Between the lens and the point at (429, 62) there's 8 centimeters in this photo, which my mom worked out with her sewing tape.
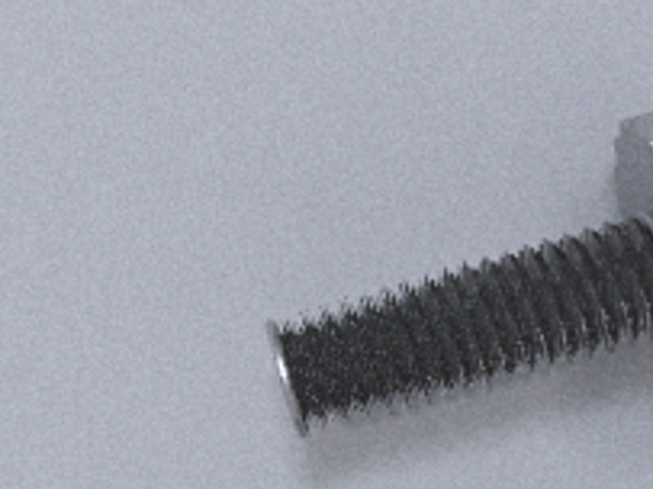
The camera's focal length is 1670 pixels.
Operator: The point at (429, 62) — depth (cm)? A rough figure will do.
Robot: That's 8 centimeters.
